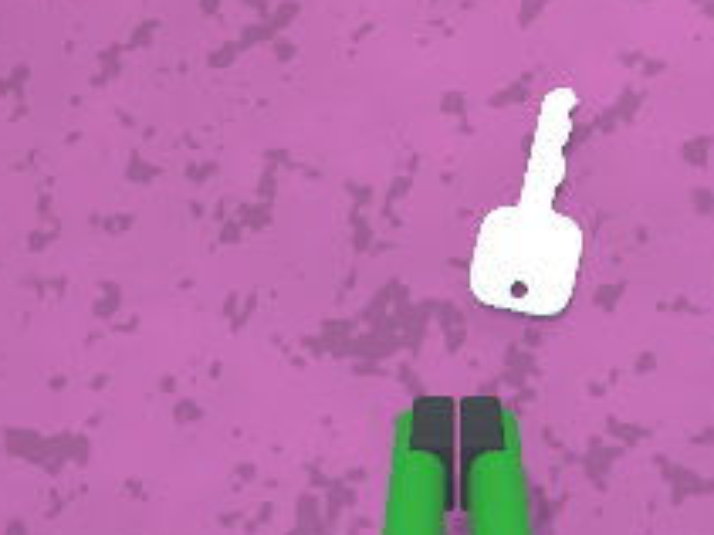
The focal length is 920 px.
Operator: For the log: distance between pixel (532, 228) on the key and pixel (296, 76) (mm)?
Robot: About 73 mm
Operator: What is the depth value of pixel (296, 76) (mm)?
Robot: About 233 mm
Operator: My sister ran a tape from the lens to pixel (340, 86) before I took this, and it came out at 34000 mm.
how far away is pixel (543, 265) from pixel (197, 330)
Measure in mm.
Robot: About 83 mm
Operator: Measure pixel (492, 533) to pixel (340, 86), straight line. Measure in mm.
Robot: About 128 mm
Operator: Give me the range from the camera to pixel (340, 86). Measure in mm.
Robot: It looks closer to 229 mm, so I'd double-check that 34000 mm.
